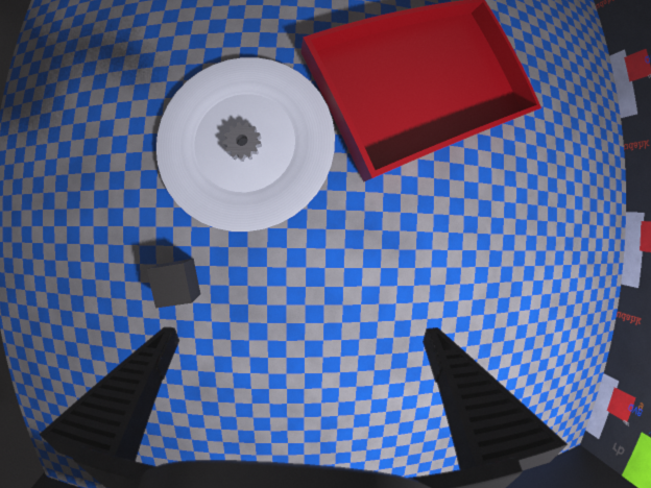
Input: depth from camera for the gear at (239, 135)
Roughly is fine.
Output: Approximately 34 cm.
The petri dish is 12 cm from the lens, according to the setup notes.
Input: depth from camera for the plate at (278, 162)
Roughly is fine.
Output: Approximately 37 cm.
